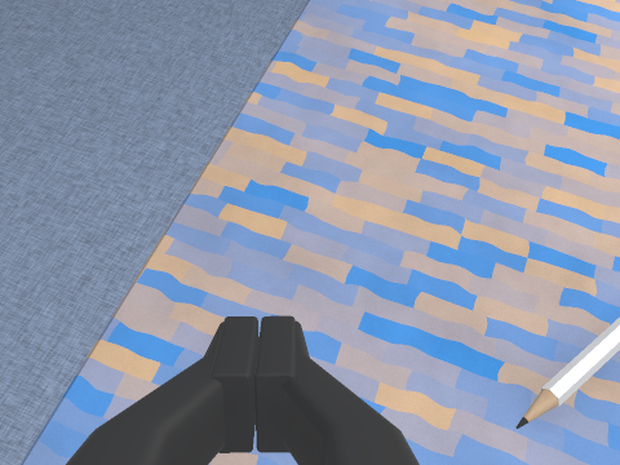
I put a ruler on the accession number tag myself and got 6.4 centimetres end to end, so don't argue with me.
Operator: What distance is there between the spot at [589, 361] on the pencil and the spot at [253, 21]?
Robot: 122.7 centimetres
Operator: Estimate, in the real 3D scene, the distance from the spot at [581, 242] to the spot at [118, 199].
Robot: 89.7 centimetres
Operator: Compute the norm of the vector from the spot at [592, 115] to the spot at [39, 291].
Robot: 86.3 centimetres
